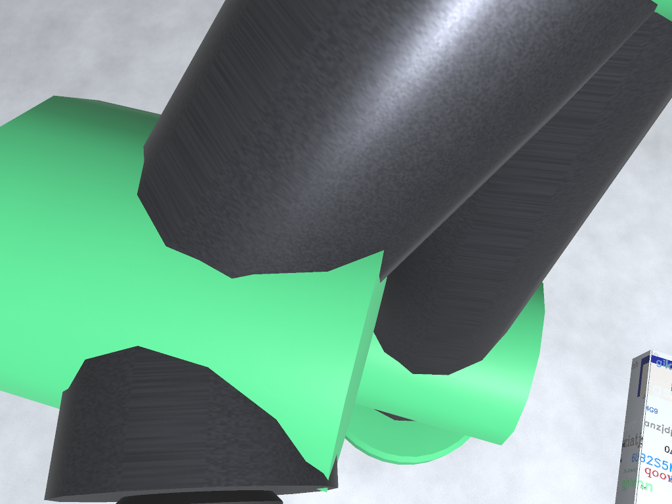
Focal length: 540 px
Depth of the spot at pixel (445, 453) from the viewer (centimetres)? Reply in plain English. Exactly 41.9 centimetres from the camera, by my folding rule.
The distance from the camera to the spot at pixel (445, 453) is 41.9 centimetres.

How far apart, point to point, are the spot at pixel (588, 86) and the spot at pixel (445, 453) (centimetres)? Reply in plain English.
Going straight from the spot at pixel (588, 86) to the spot at pixel (445, 453) covers 35.1 centimetres.

